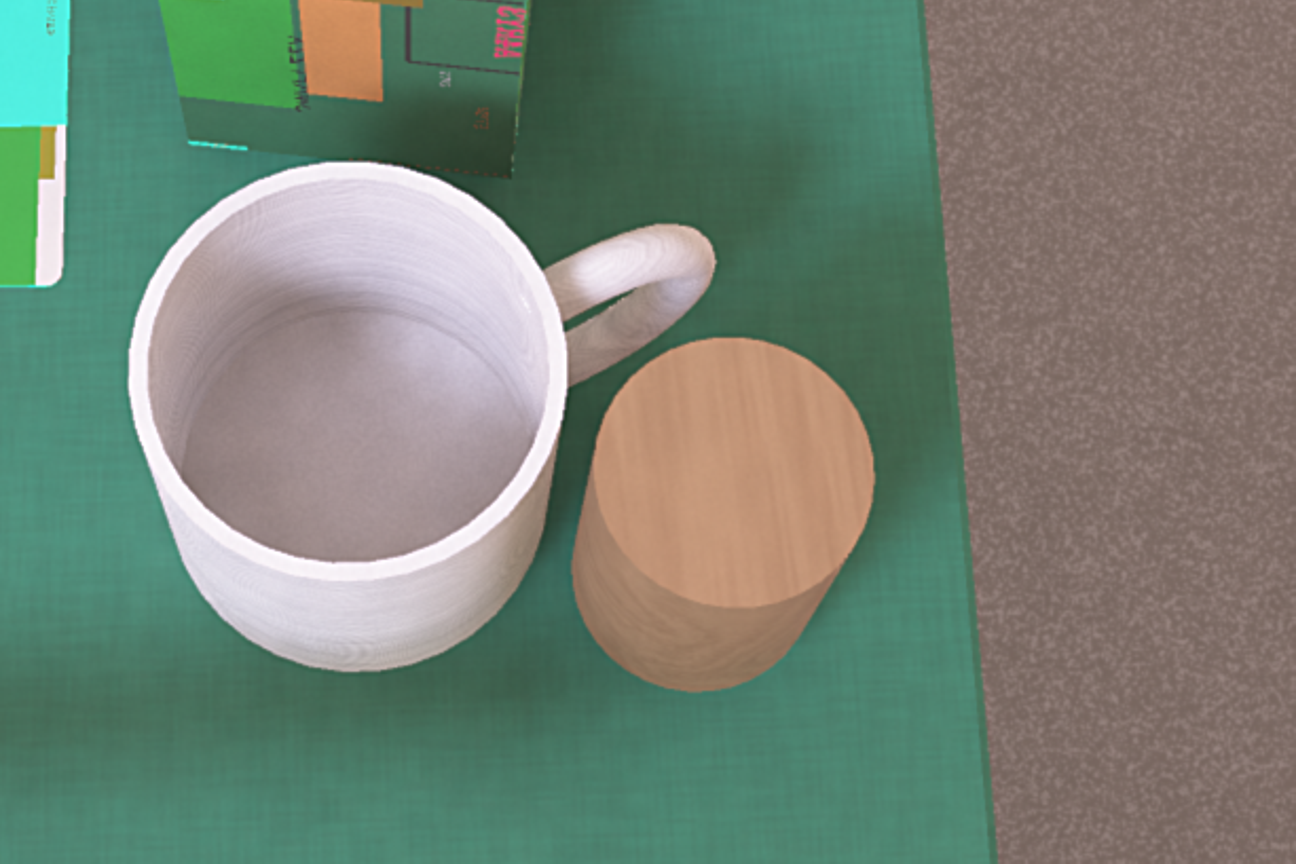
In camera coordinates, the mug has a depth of 0.58 meters.
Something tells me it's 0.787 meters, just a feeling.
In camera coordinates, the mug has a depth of 0.58 meters.
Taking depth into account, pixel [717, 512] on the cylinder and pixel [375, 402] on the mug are 0.103 meters apart.
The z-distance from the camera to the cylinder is 0.498 meters.
